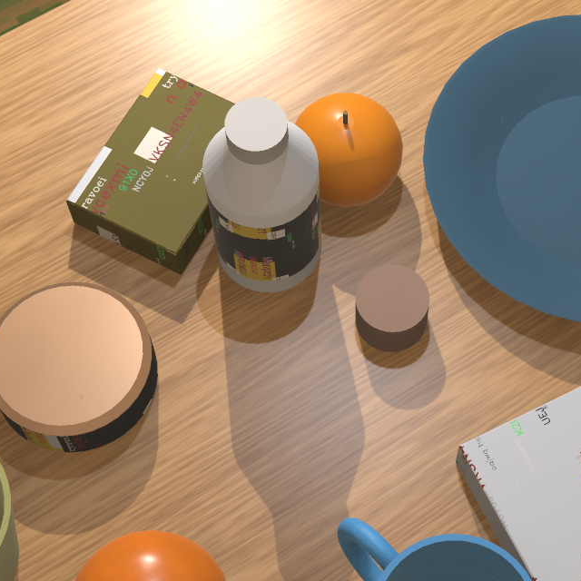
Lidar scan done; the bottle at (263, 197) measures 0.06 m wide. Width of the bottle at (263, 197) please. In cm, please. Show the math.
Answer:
Actual span = 6.0 cm (given)
So the width is 6.0 cm.
